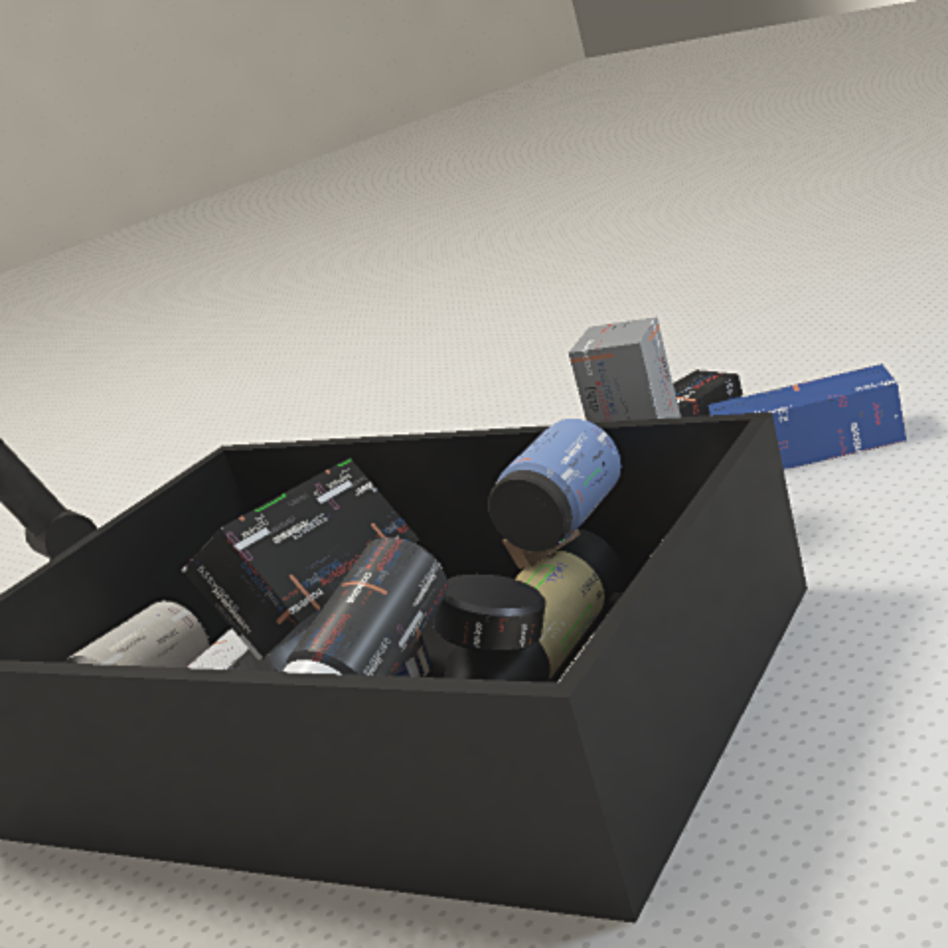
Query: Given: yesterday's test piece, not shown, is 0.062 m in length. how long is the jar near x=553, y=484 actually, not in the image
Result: 0.122 m
